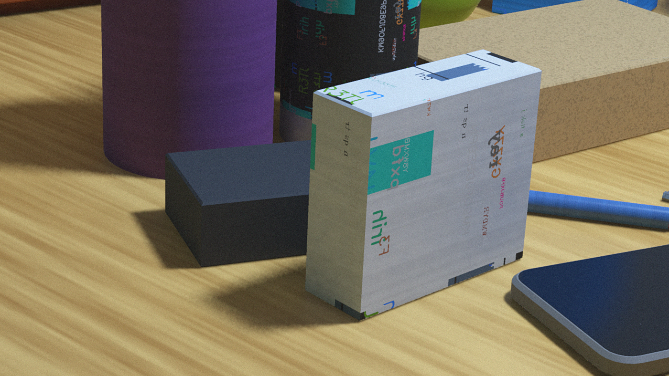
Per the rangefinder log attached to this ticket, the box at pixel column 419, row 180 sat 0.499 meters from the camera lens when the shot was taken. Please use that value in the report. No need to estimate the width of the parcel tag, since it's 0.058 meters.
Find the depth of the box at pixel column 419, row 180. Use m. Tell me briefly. 0.499 meters.
